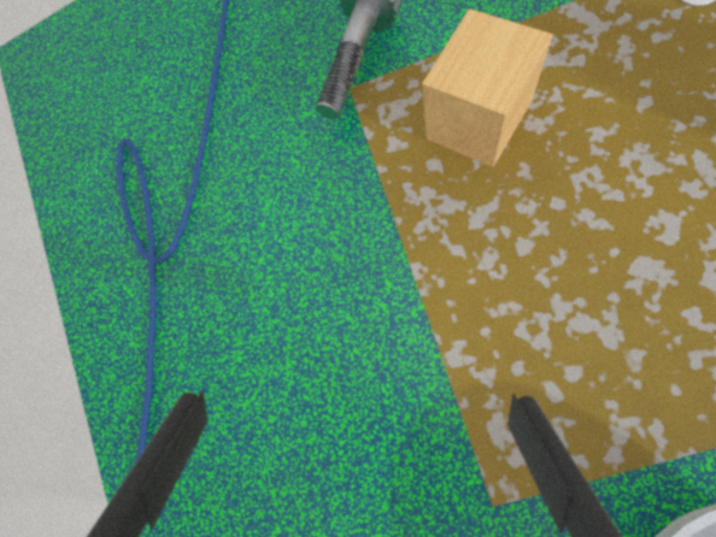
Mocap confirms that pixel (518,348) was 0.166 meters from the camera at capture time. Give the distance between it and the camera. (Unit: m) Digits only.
0.166
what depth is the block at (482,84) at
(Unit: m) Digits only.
0.154
